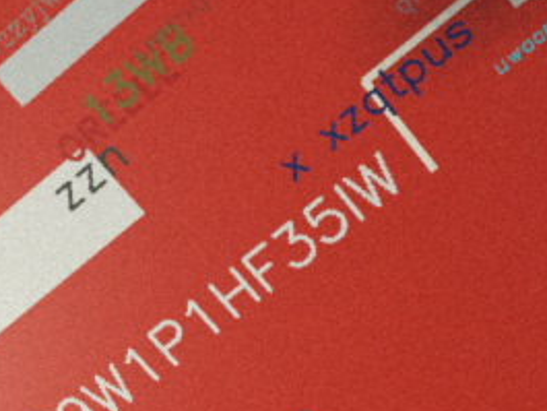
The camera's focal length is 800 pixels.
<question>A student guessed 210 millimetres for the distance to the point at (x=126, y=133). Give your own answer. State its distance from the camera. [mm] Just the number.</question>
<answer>231</answer>
